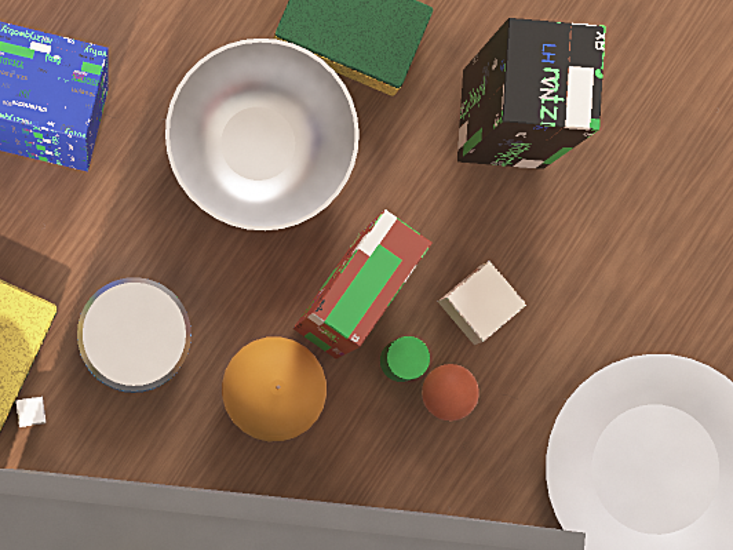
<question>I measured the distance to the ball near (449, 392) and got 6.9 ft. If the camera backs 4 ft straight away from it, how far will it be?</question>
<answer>10.9 ft</answer>
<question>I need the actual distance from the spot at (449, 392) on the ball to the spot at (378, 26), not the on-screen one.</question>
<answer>1.2 ft</answer>
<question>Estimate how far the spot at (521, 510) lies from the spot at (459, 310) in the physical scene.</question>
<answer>0.7 ft</answer>
